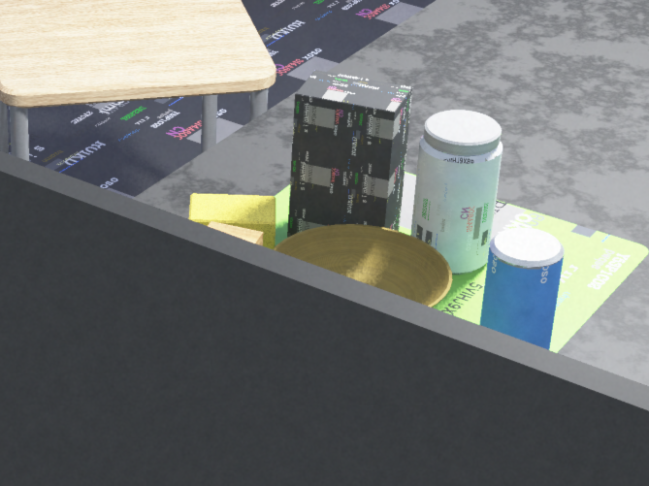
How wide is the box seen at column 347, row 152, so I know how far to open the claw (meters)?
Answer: 0.11 meters
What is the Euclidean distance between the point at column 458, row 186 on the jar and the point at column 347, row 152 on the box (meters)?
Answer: 0.12 meters
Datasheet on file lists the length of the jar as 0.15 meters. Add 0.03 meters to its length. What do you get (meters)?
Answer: 0.18 meters
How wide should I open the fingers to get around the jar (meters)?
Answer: 0.08 meters
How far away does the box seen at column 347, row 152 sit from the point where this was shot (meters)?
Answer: 1.86 meters
